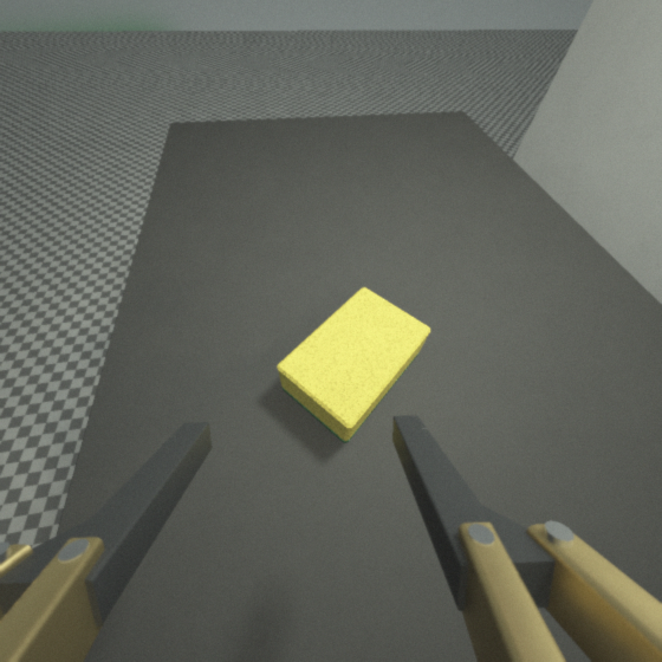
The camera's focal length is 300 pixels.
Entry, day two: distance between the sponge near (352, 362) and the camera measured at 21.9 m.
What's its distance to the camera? Roughly 21.9 cm. The 21.9 m figure must have the wrong number or unit.
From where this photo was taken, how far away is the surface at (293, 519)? Around 19.7 cm.
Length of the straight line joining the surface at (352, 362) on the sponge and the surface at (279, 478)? About 9.6 cm apart.
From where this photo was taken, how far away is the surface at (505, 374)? It's 26.2 cm away.
